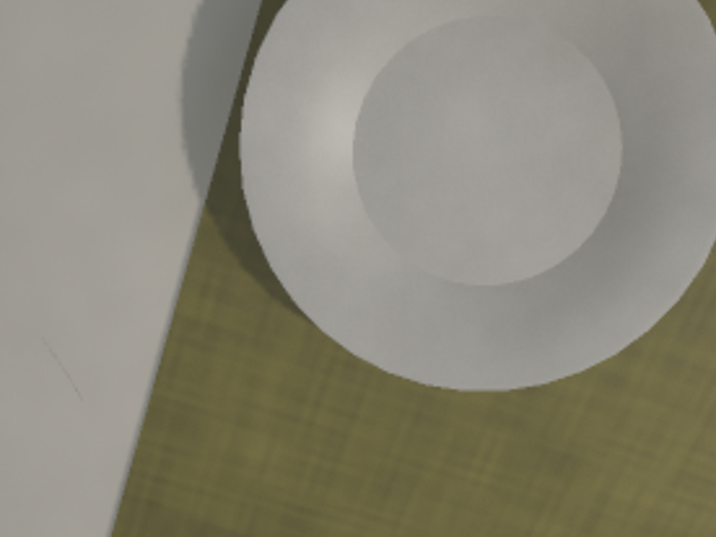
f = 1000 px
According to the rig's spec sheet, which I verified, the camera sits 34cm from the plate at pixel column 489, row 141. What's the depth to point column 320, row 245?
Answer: 34.6cm.
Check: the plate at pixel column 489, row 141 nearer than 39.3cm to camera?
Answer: yes
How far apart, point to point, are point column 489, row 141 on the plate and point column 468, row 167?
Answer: It comes to 1.1cm.
